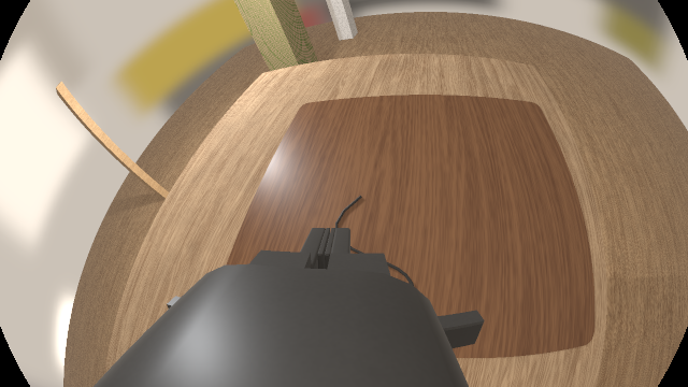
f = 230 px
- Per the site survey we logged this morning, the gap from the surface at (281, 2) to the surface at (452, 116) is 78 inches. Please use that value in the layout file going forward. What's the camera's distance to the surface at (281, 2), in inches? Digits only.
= 55.5
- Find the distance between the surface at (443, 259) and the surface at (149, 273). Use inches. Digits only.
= 18.6
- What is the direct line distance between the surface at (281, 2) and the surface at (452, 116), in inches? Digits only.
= 78
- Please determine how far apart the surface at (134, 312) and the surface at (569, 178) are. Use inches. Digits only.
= 28.6
